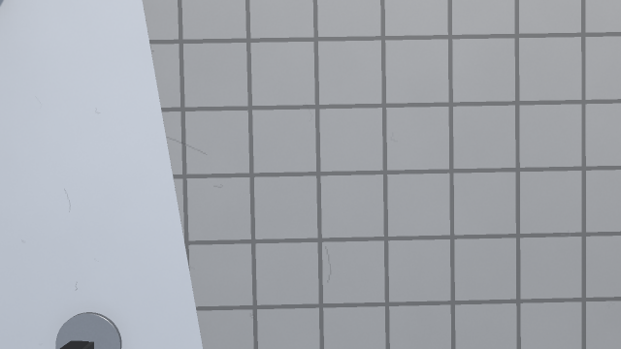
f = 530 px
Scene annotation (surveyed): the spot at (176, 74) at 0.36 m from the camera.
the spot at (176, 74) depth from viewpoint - 0.36 m
